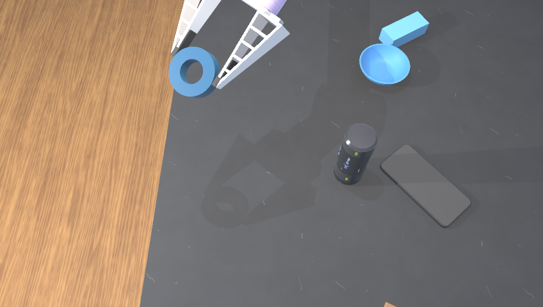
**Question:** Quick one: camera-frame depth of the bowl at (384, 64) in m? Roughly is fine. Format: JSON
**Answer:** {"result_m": 1.01}

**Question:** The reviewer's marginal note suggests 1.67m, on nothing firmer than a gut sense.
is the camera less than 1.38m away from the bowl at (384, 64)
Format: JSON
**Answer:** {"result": true}

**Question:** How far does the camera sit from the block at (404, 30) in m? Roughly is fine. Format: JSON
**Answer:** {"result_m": 1.02}

